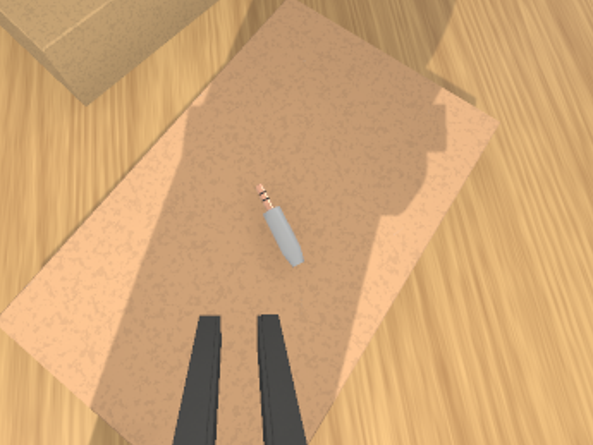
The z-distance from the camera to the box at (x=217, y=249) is 0.148 m.
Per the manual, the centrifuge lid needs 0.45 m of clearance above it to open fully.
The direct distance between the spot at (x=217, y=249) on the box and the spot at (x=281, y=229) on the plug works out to 0.031 m.
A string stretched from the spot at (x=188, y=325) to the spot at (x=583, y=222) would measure 0.224 m.
